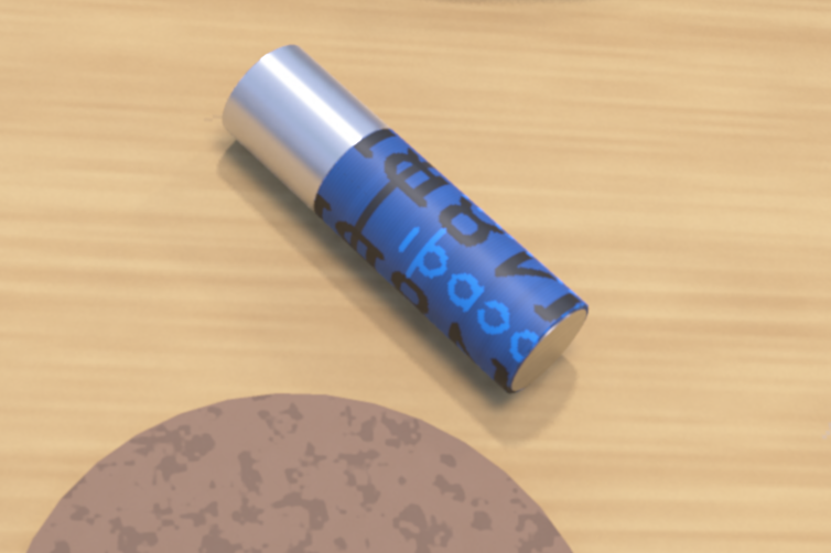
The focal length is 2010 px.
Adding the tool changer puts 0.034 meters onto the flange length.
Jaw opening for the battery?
It's about 0.018 meters across.
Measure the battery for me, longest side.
That's around 0.066 meters.
